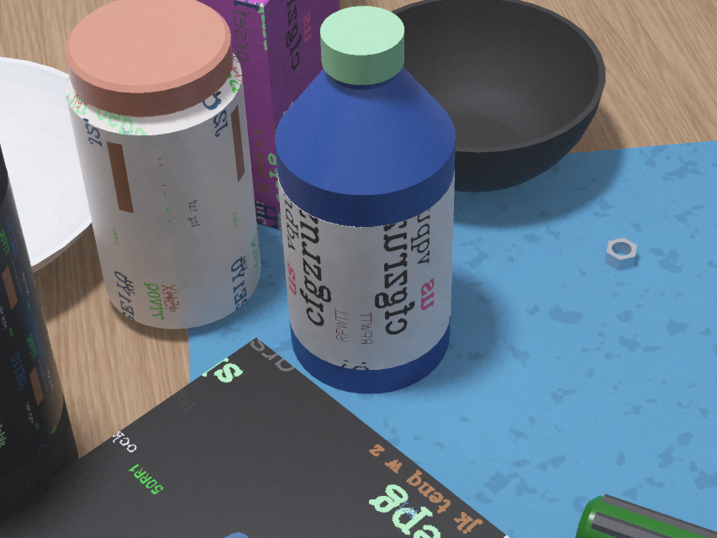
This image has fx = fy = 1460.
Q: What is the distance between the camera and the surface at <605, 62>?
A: It's roughly 0.771m from the lens.
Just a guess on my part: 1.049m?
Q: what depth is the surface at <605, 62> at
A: 0.771m, roughly.
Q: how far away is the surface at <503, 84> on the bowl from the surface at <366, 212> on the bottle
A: Around 0.222m.
